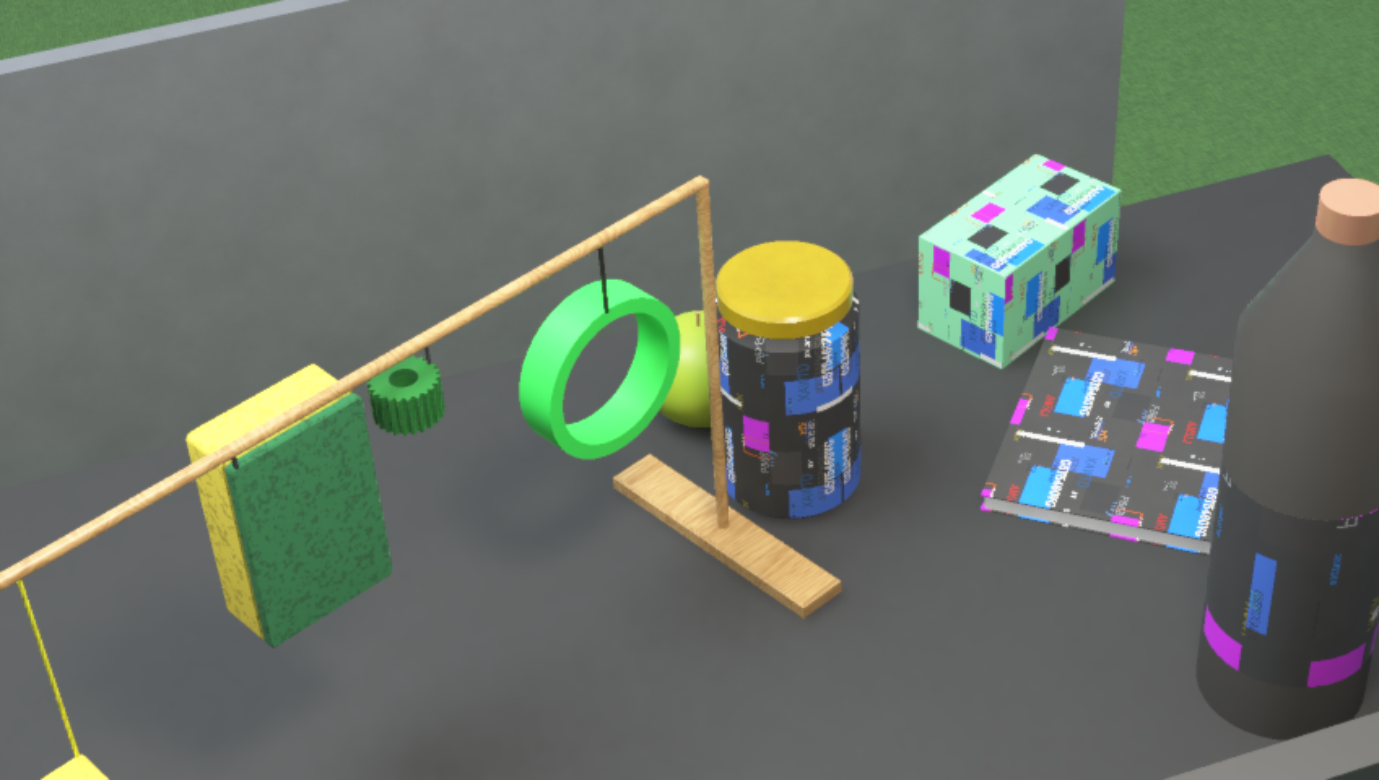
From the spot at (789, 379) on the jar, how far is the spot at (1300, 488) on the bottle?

30.3 cm.

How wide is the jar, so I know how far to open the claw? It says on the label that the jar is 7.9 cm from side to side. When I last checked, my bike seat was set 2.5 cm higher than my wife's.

7.9 cm.

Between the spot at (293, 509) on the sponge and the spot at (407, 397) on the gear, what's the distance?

7.5 cm.

